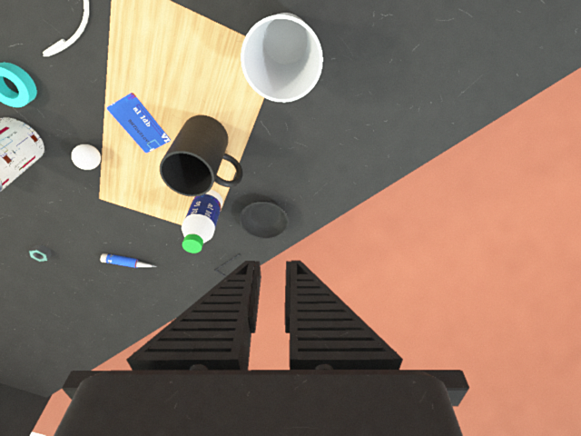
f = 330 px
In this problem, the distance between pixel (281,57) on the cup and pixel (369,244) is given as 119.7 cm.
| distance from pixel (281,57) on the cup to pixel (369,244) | 119.7 cm |
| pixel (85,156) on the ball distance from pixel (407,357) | 224.8 cm |
